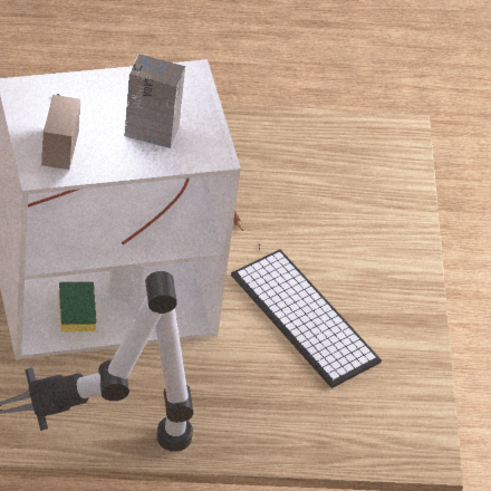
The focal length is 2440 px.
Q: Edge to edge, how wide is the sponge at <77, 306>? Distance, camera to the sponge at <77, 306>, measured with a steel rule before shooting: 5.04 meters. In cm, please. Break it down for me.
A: Depth = 504.0 cm (from the question)
Opposite edges: (59, 306), (94, 306)
Apparent size = 94 − 59 = 35 px
Real size = depth × apparent size ÷ focal length = 504.0 × 35 ÷ 2440 = 7.2 cm
